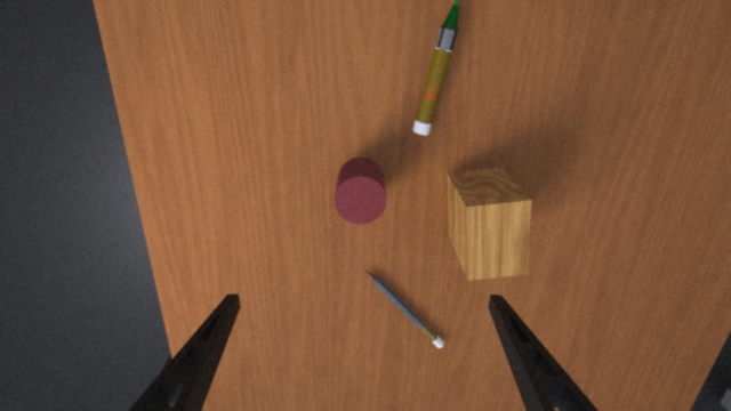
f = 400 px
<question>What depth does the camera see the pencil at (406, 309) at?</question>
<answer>0.36 metres</answer>
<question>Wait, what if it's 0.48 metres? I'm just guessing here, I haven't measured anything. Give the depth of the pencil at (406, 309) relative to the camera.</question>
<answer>0.36 metres</answer>
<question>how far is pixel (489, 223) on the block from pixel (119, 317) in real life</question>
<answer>1.23 metres</answer>
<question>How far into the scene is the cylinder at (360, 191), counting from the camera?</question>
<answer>0.27 metres</answer>
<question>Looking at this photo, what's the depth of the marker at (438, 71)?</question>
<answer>0.27 metres</answer>
